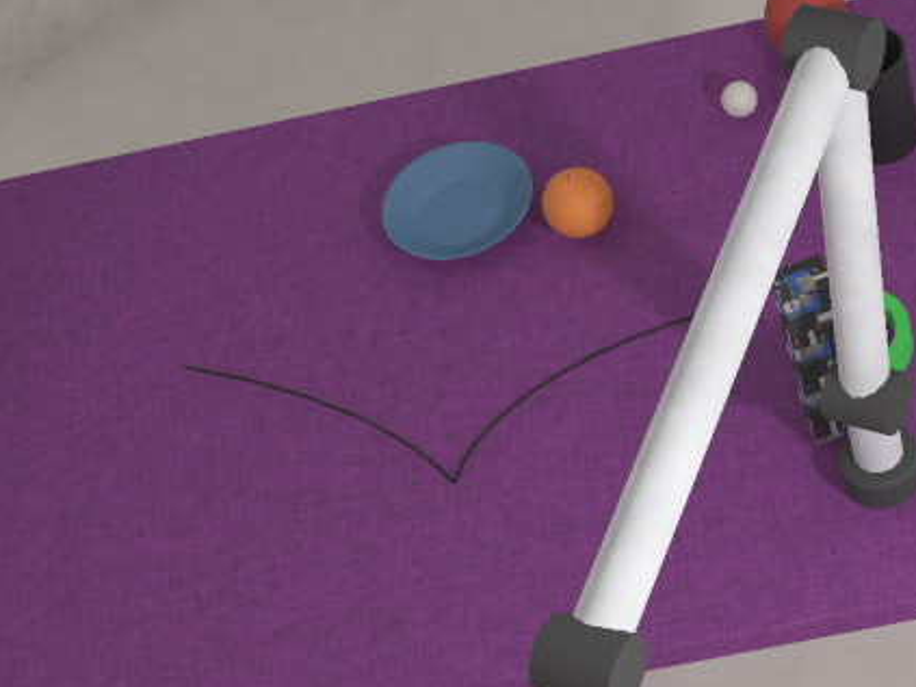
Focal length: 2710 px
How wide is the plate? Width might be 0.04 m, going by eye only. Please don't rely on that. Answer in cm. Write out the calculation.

Distance from the camera ≈ 249.3 cm
Opposite edges: (388, 234), (526, 165)
Apparent size = sqrt((526 - 388)^2 + (234 - 165)^2) = 154 px
True size = distance from the camera * apparent size / focal length = 249.3 * 154 / 2710 = 14.2 cm
